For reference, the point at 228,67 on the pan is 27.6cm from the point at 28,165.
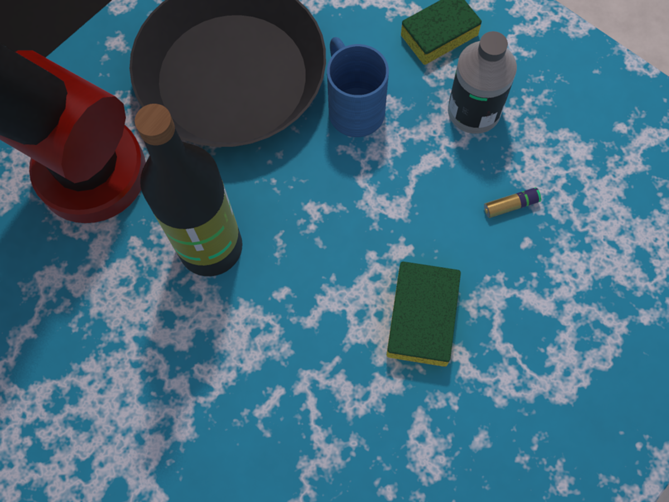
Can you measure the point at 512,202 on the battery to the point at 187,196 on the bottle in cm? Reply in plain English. 39.6cm
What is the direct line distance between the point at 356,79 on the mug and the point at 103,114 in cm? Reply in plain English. 32.1cm
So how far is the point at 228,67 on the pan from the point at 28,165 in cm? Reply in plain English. The stated value is 27.6cm.
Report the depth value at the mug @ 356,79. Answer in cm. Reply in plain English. It's 100.5cm away.
